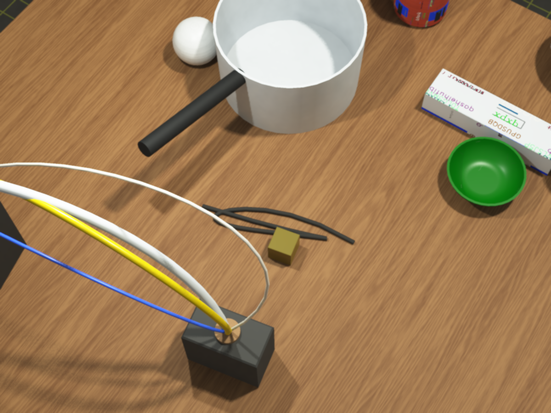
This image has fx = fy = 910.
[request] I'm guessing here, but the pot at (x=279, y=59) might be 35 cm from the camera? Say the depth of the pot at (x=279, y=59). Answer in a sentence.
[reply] I'd estimate 129 cm.
